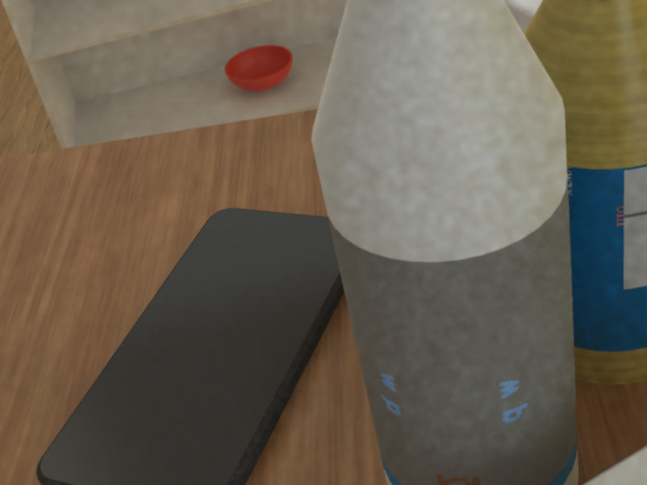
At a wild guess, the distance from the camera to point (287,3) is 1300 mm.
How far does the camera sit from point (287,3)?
1512 mm.

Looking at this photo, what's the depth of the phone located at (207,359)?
362 mm.

